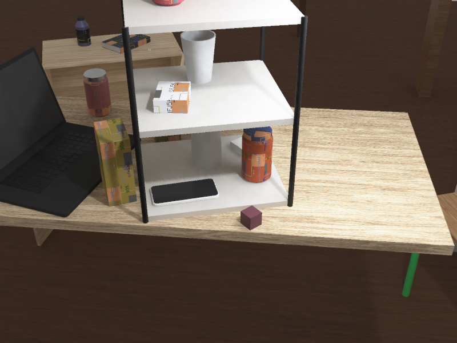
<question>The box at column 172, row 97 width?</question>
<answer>7.3 centimetres</answer>
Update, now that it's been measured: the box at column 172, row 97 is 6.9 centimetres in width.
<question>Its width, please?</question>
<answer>6.9 centimetres</answer>
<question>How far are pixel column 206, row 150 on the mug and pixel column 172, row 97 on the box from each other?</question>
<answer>20.2 centimetres</answer>
